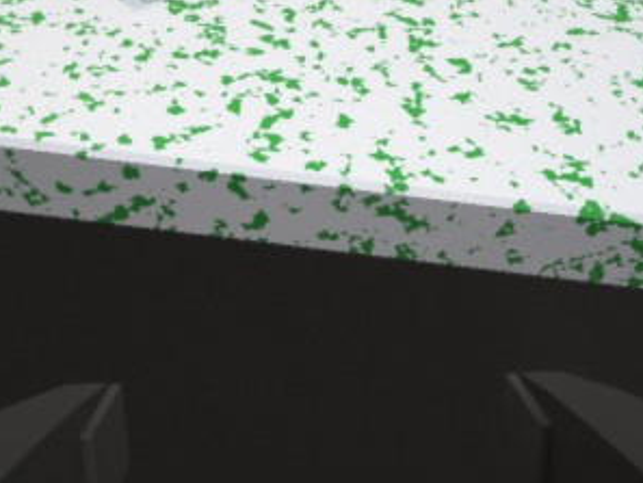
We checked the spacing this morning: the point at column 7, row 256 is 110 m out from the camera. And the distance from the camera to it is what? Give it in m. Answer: About 1.334 m, going by the photo. Is 110 m a typo?
